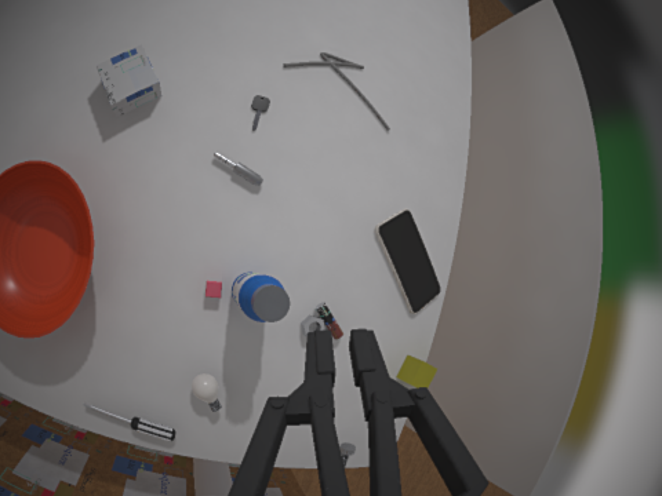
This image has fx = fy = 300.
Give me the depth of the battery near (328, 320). Approx. 35.8 cm
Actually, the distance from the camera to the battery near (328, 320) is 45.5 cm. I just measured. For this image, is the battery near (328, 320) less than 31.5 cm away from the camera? No
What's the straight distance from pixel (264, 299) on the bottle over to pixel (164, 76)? Approx. 39.9 cm
